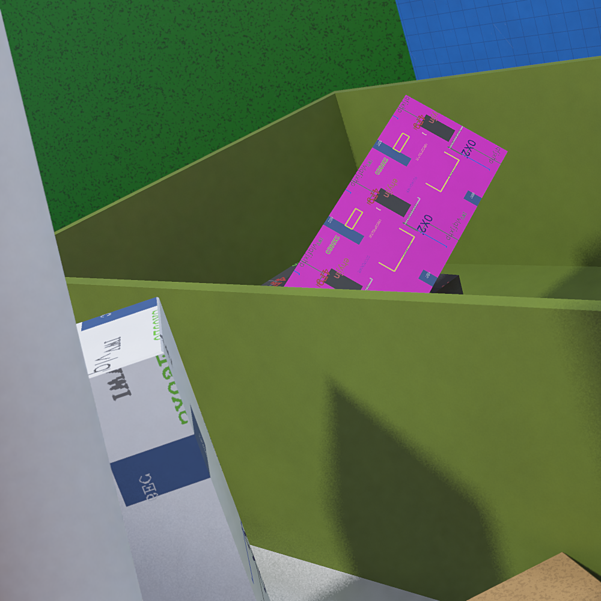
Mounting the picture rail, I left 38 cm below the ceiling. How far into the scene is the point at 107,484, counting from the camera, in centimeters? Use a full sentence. The depth of the point at 107,484 is 30.4 cm.
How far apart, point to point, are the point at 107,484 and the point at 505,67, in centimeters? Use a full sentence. The direct distance between the point at 107,484 and the point at 505,67 works out to 115.1 cm.
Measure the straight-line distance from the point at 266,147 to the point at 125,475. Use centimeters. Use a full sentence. The vector from the point at 266,147 to the point at 125,475 has a length of 54.9 cm.
